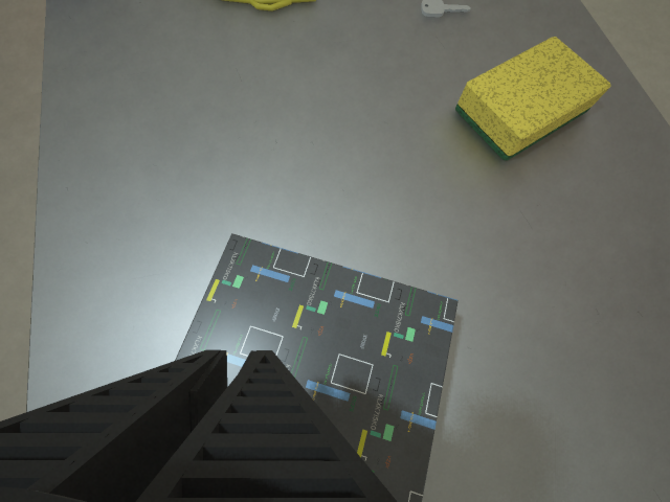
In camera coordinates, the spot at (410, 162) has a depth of 30.8 cm.
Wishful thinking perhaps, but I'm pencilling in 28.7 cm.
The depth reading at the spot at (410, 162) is 30.8 cm.
